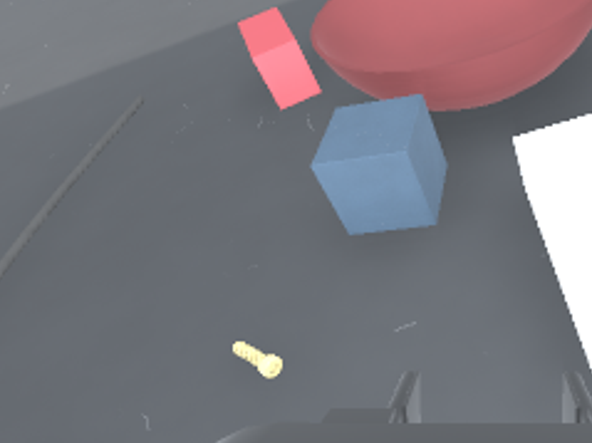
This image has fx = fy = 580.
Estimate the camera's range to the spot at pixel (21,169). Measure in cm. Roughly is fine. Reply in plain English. The camera depth at the spot at pixel (21,169) is 55cm.
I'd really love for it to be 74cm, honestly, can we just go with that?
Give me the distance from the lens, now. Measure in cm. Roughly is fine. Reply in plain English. The range from the camera to the spot at pixel (21,169) is 55cm.
